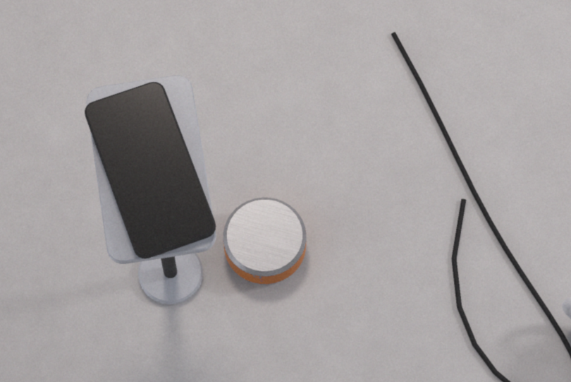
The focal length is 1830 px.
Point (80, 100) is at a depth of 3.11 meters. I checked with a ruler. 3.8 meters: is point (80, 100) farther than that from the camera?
No.
